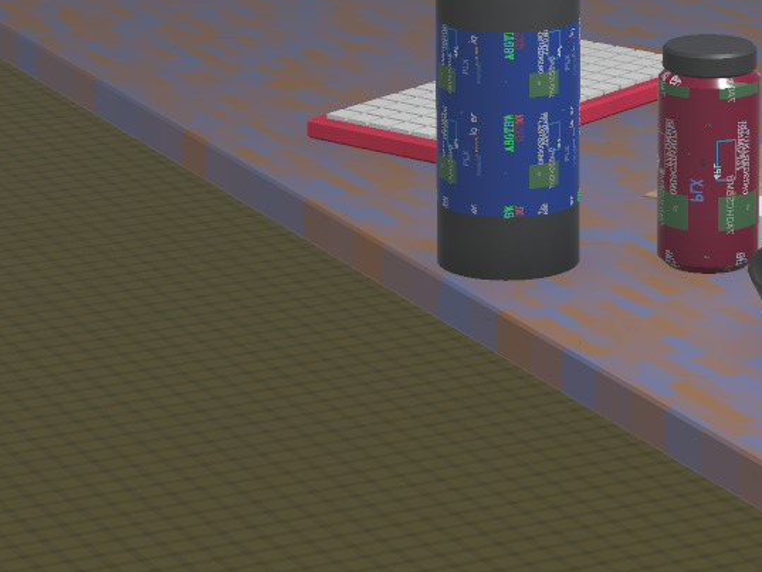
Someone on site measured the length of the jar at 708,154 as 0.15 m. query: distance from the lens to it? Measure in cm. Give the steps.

True size ≈ 15.0 cm, as given
Opposite edges: (708, 34), (708, 273)
Size in pixels = 273 − 34 = 239 px
Focal length ≈ 3930 px
Distance = focal length × true size / size in pixels = 3930 × 15.0 / 239 = 246.7 cm
